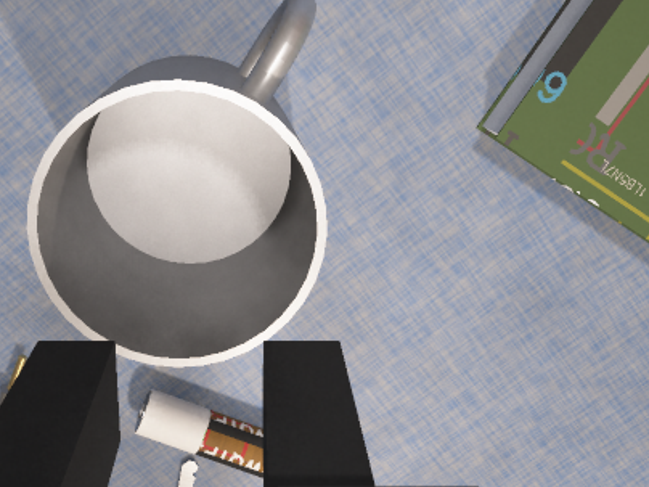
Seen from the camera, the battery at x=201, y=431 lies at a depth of 35 centimetres.
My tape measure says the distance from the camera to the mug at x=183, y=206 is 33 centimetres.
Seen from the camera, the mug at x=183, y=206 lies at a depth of 33 centimetres.
